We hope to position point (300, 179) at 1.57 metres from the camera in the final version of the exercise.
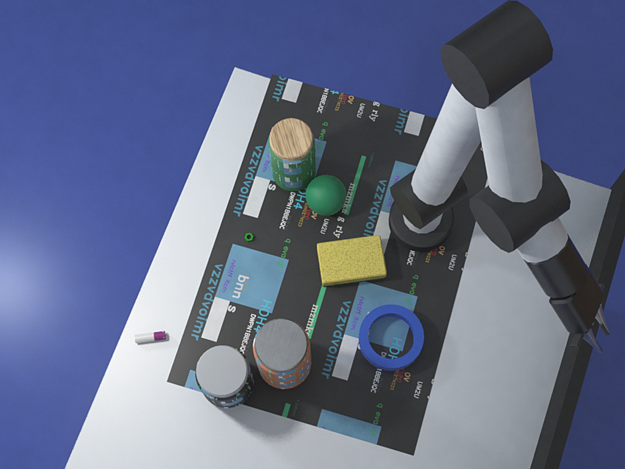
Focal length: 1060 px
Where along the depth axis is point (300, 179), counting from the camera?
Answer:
1.78 metres
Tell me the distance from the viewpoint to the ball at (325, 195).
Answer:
1.76 metres
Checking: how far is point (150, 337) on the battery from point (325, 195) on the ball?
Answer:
0.37 metres
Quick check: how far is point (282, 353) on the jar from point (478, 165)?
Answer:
0.51 metres
